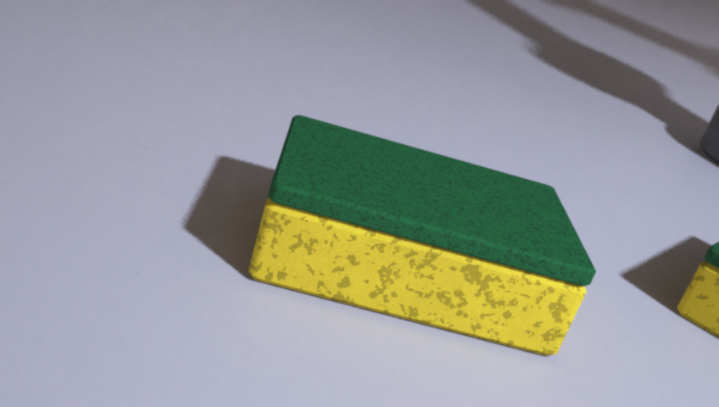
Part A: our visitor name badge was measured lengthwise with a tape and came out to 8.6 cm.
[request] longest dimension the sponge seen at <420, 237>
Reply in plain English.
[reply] I'd say 9.5 cm.
